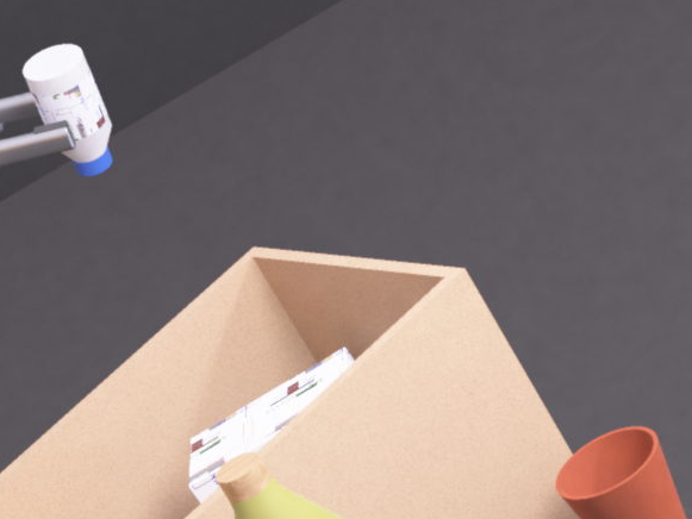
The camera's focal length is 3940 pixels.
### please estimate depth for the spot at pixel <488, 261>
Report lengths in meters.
4.76 meters

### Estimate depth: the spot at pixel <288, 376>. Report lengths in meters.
2.93 meters

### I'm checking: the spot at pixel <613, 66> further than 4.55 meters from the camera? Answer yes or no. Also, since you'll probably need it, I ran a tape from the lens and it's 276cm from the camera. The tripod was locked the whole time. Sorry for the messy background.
No

